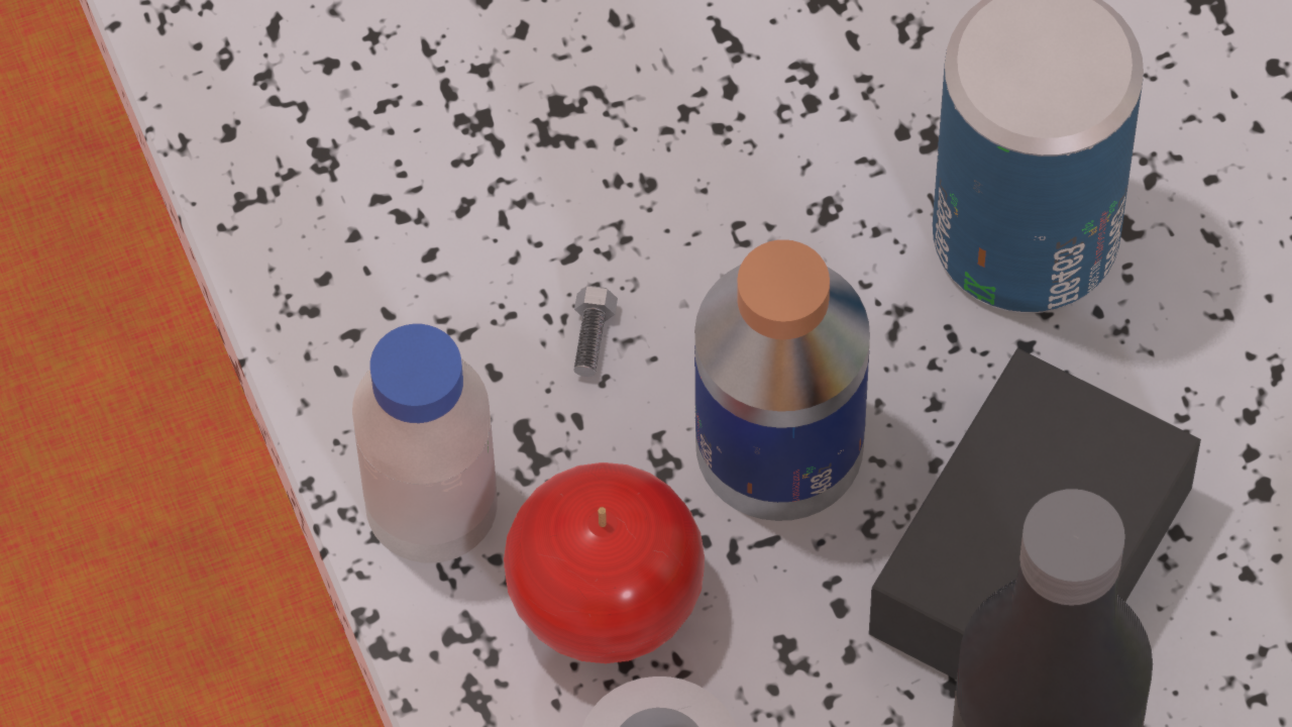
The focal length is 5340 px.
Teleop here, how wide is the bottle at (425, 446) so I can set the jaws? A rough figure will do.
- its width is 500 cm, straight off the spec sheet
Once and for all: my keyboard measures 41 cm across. Roughly 4 cm. The 500 cm figure must have the wrong number or unit.
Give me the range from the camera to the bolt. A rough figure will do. around 185 cm
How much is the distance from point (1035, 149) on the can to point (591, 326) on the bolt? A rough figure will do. around 18 cm
